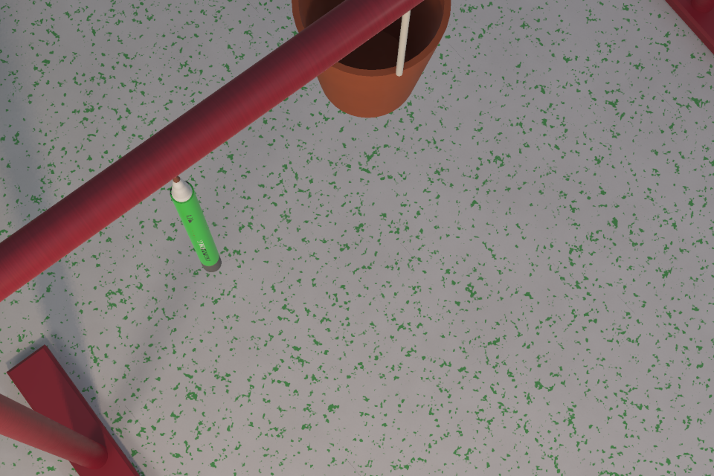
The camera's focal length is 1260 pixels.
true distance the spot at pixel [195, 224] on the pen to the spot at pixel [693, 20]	50.1 centimetres.
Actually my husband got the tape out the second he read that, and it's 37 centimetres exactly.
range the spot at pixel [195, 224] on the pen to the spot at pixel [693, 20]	37 centimetres.
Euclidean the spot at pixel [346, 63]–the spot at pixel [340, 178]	17.7 centimetres.
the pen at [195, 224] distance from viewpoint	38.3 centimetres.
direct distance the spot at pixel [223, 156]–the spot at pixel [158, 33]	7.6 centimetres.
